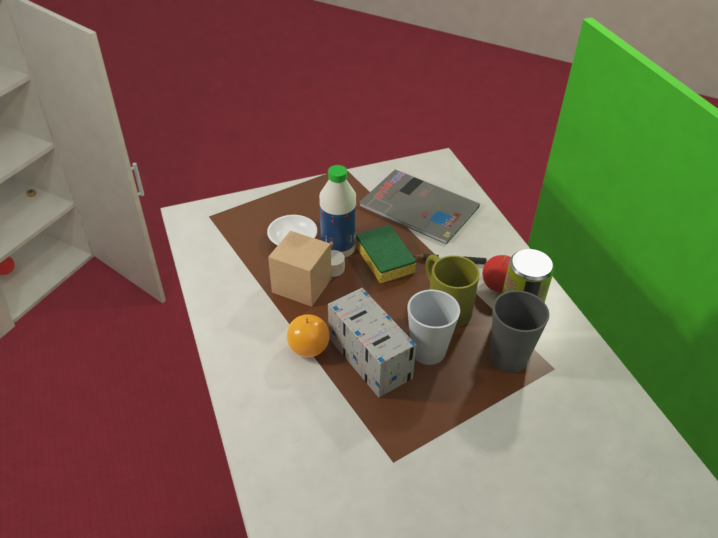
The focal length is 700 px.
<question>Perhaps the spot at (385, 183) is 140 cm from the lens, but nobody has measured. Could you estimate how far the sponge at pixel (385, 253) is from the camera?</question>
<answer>118 cm</answer>
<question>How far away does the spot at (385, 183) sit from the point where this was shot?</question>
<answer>135.2 cm</answer>
